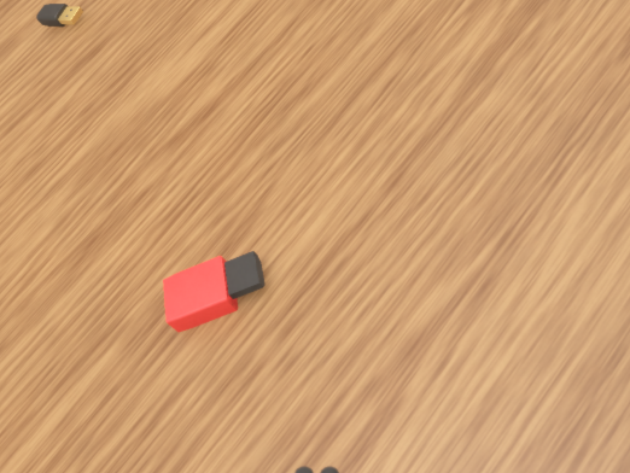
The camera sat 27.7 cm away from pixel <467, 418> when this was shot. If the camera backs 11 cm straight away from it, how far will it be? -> 38.7 cm
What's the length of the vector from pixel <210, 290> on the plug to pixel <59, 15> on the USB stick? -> roughly 26.9 cm
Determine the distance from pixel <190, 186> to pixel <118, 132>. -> roughly 7.2 cm
